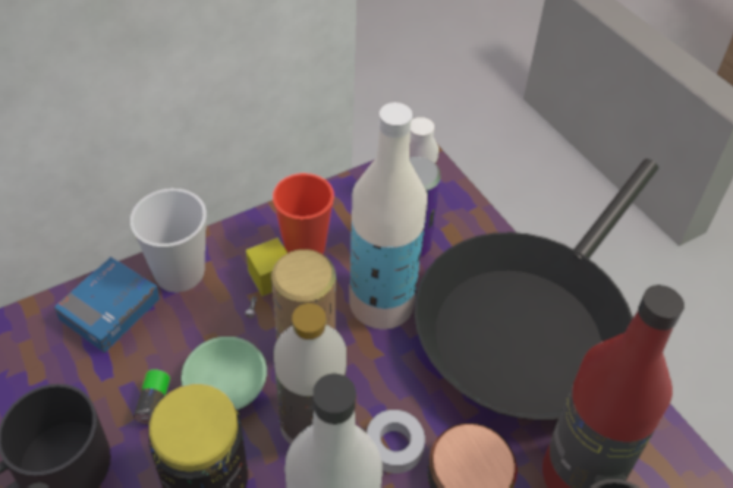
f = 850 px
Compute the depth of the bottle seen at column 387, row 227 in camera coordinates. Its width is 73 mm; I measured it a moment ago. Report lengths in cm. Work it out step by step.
Physical size = 7.3 cm (your figure)
Endpoints: (352, 214), (423, 216)
Apparent size = √((423 − 352)² + (216 − 214)²) = 71 px
Depth = focal length × physical size ÷ apparent size = 850 × 7.3 ÷ 71 = 87.4 cm
